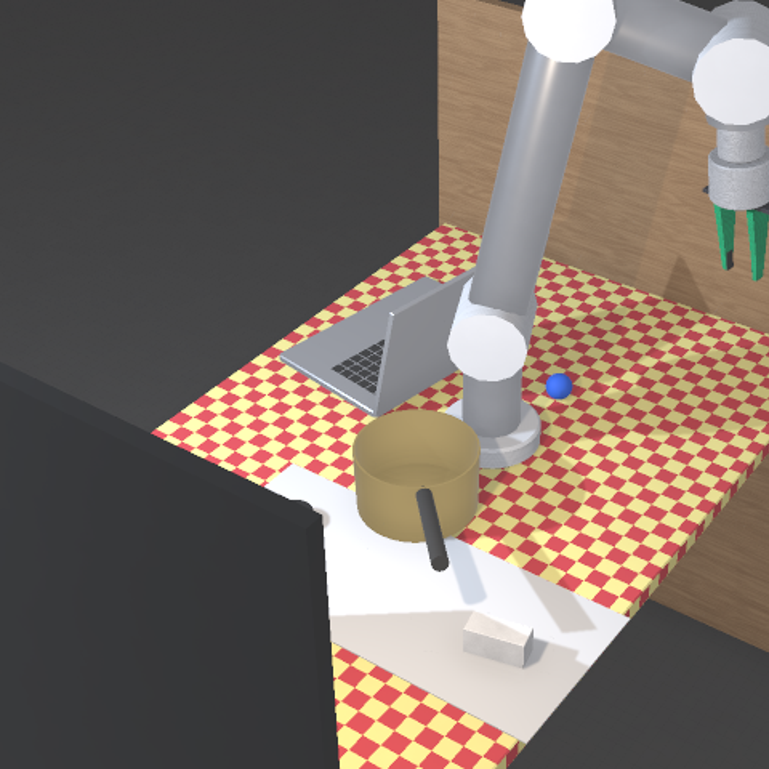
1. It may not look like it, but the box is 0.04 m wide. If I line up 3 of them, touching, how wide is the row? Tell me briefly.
It works out to 0.12 m.
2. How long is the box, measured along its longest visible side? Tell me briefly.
The true length of the box, not its pixel size, is 0.07 m.
